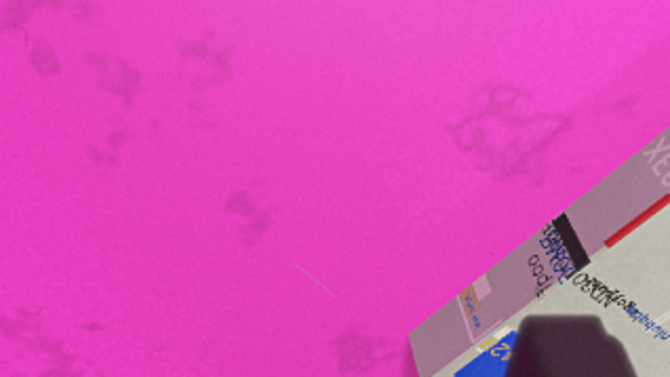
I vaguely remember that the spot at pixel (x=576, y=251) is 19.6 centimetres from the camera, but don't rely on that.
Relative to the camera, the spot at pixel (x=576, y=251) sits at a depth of 24.8 centimetres.
